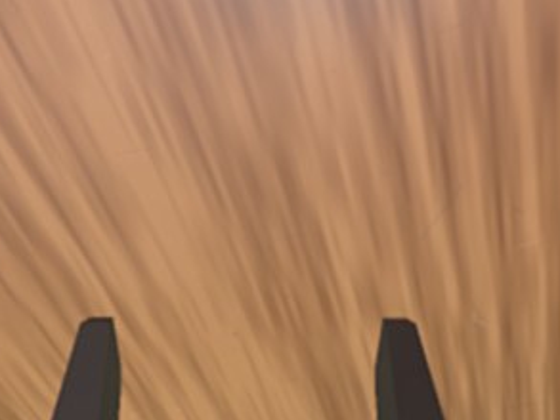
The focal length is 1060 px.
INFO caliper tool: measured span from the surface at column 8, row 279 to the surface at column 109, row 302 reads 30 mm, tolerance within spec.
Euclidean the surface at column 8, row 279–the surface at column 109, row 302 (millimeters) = 30
